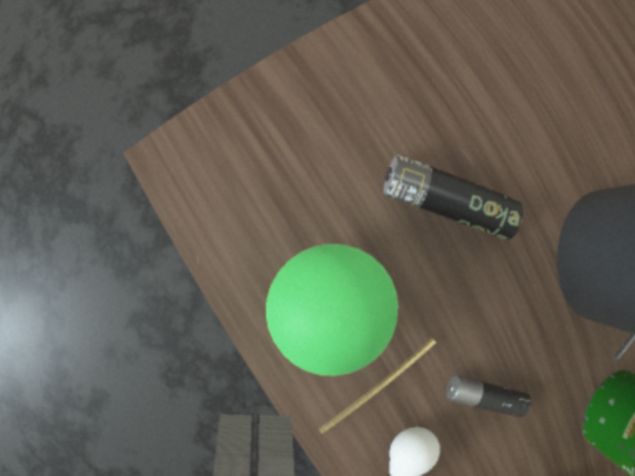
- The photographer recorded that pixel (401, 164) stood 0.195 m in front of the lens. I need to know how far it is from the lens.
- 0.195 m
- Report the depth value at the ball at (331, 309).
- ~0.155 m
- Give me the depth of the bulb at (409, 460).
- ~0.19 m
